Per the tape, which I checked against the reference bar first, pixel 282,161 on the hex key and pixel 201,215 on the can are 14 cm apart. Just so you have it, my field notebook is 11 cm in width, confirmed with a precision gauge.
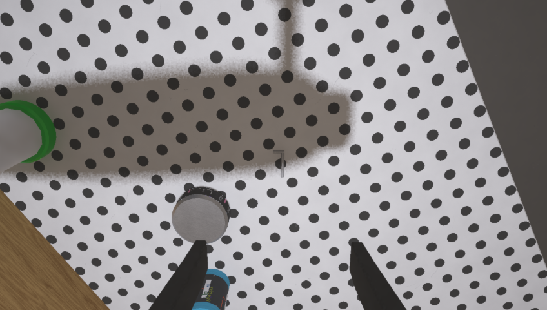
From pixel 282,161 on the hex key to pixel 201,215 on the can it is 14 cm.
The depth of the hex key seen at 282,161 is 50 cm.
